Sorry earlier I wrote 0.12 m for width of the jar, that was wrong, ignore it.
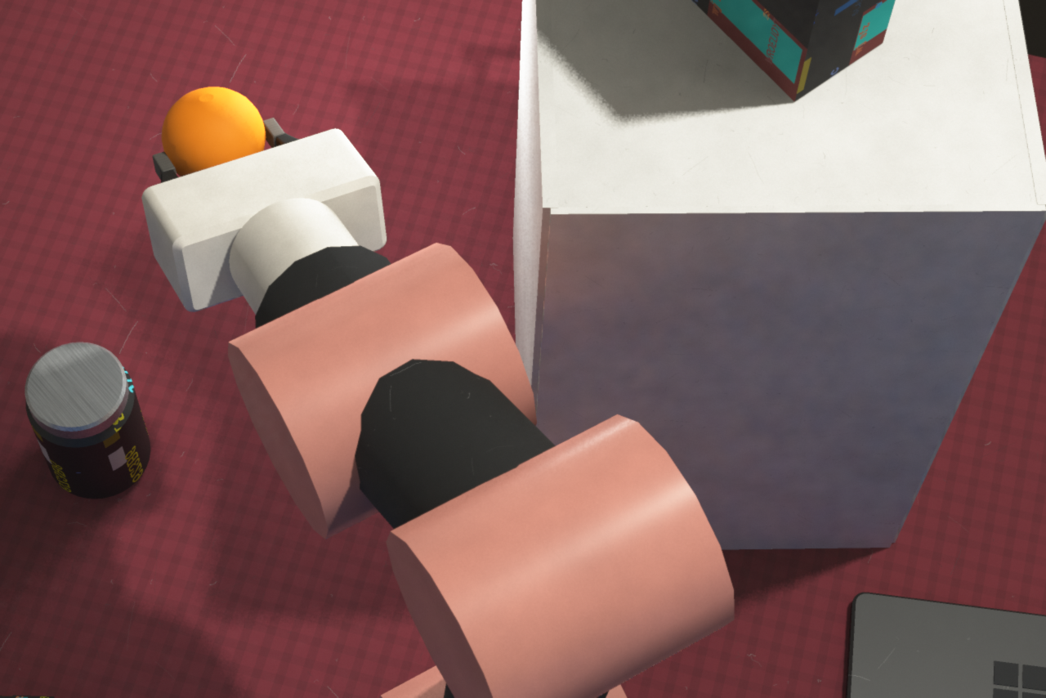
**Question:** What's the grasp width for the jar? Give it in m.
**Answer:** 0.07 m wide.

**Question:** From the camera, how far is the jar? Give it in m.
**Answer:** The jar sits about 1.34 m away.

